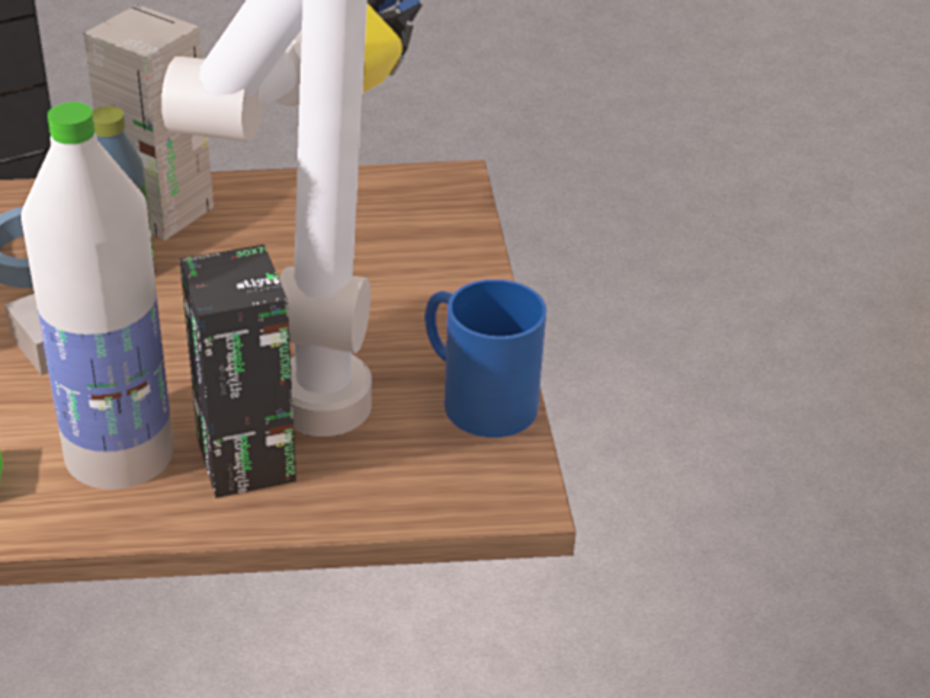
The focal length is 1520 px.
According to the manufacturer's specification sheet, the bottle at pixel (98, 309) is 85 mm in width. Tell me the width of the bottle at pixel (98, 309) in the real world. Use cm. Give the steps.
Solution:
Real size ≈ 8.5 cm (given)
So the width is 8.5 cm.
